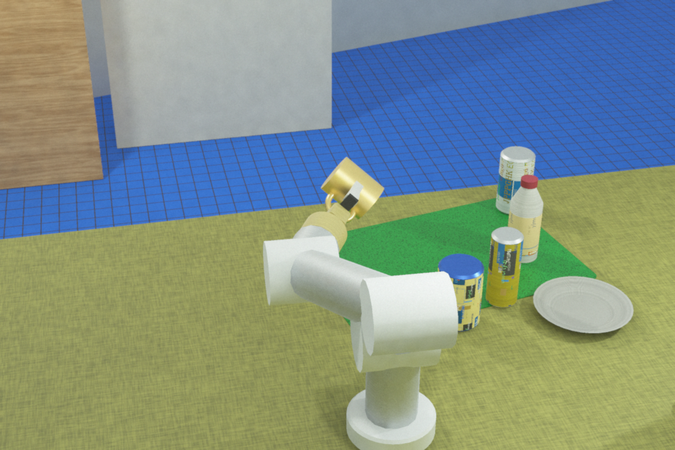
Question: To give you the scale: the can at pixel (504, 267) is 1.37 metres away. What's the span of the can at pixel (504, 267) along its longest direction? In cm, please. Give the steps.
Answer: Distance from the camera ≈ 137.0 cm (from the question)
Edges: (500, 308), (508, 227)
Size in the image = √((508 − 500)² + (308 − 227)²) = 81 px
Focal length ≈ 1050 px
True size = distance from the camera × size in the image / focal length = 137.0 × 81 / 1050 = 10.6 cm
